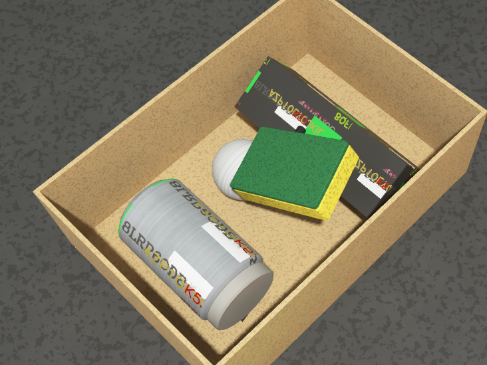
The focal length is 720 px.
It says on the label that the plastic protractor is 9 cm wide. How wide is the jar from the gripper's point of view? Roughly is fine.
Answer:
8 cm
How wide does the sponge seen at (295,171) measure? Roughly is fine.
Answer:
8 cm
